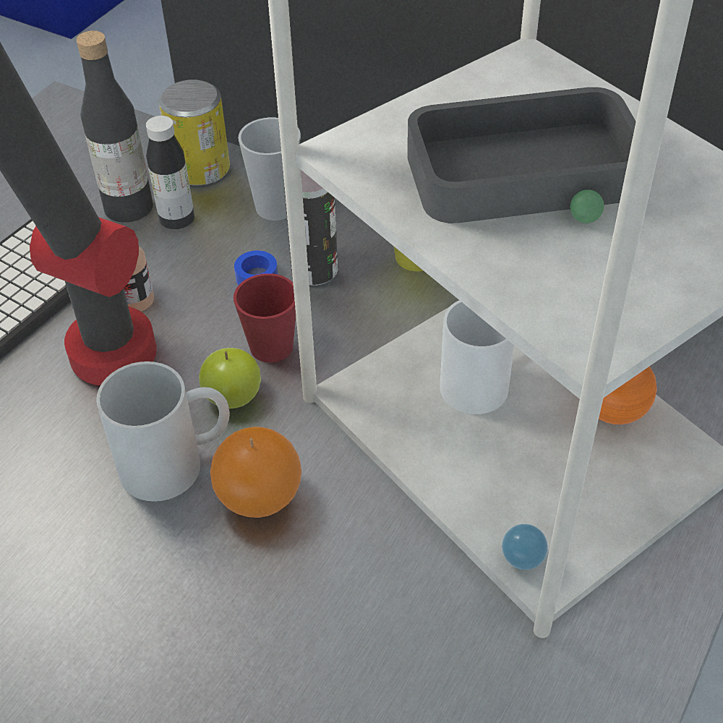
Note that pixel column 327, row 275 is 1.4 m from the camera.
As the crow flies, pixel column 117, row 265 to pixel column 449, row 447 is 0.417 m.
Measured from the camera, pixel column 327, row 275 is 1.4 m away.
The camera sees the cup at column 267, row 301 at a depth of 1.323 m.
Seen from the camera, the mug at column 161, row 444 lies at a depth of 1.122 m.
